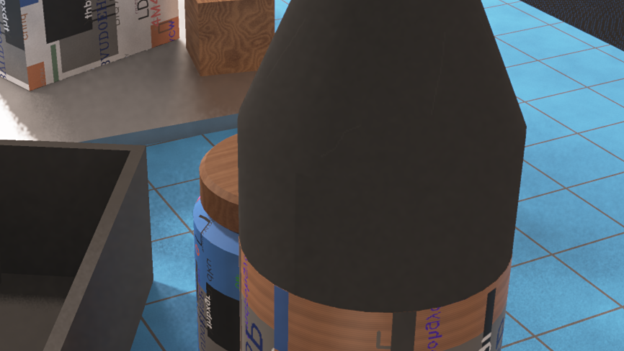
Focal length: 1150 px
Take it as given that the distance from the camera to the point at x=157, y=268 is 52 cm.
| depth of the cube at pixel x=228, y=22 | 68 cm |
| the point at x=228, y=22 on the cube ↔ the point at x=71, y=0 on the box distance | 9 cm |
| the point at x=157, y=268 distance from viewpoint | 52 cm |
